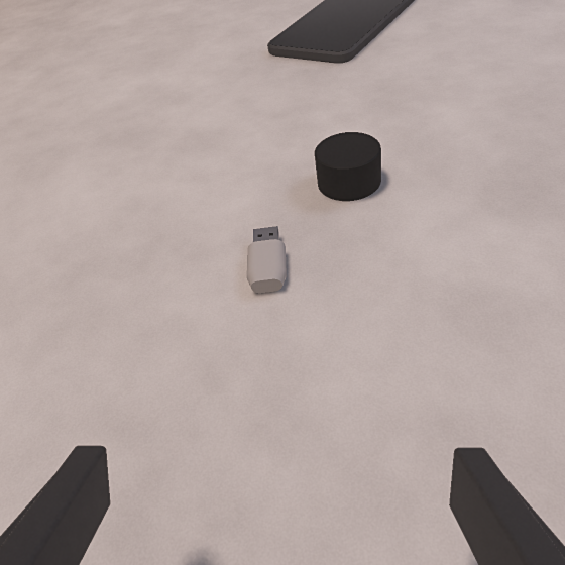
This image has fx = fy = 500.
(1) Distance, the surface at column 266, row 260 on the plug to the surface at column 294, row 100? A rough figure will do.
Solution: 0.17 metres
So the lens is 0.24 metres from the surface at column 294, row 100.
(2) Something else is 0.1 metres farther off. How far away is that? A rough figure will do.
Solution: 0.34 metres
